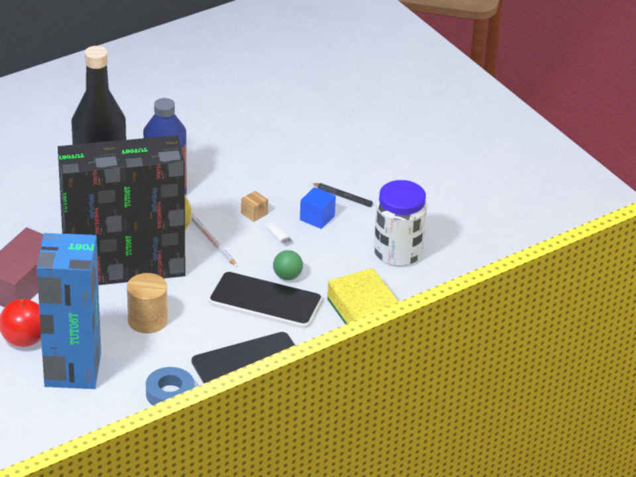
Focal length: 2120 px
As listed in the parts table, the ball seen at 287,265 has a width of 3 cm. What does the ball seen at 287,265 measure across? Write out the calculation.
Physical size = 3.0 cm (from the question)
There's nothing to calculate: the width is 3.0 cm.
